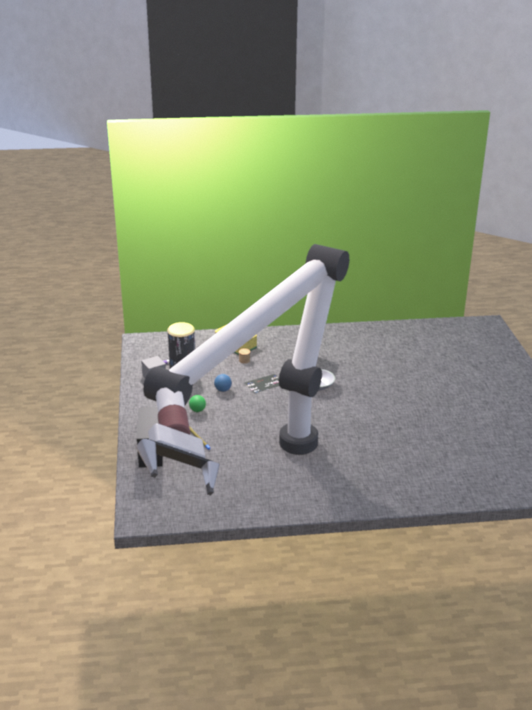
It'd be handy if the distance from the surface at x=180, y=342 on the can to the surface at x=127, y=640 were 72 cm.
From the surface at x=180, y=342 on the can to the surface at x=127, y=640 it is 96 cm.
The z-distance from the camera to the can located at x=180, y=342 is 220 cm.
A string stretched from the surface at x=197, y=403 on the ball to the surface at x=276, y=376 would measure 25 cm.
